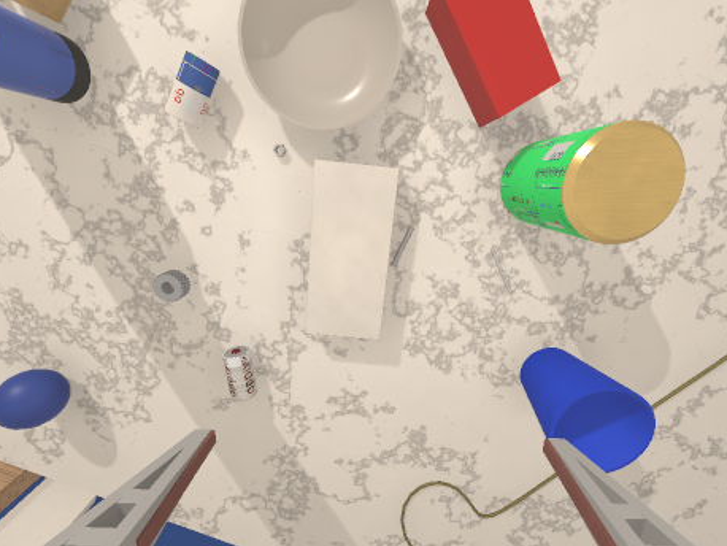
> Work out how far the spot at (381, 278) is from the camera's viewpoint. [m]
About 0.3m.
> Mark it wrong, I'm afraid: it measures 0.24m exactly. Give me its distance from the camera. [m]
0.24m.
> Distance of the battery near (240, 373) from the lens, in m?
About 0.27m.
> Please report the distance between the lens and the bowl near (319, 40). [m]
About 0.21m.
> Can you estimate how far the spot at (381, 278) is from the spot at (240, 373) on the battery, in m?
About 0.14m.
